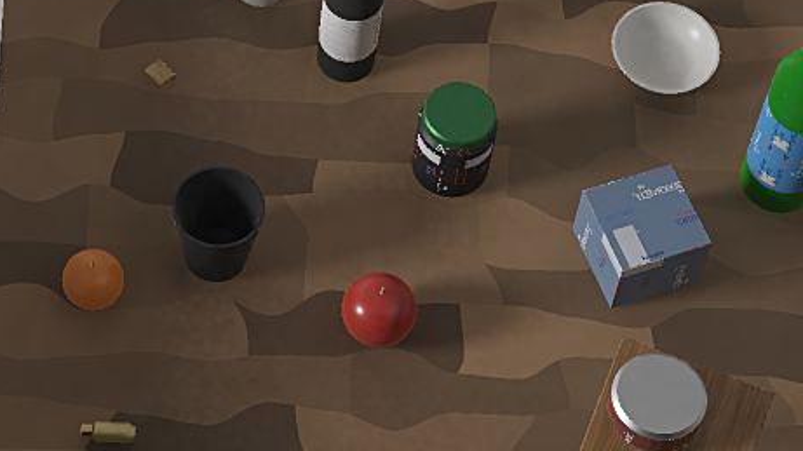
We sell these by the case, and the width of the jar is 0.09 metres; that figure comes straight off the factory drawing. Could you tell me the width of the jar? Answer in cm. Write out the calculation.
Physical size ≈ 9.0 cm (given)
There's nothing to calculate: the width is 9.0 cm.
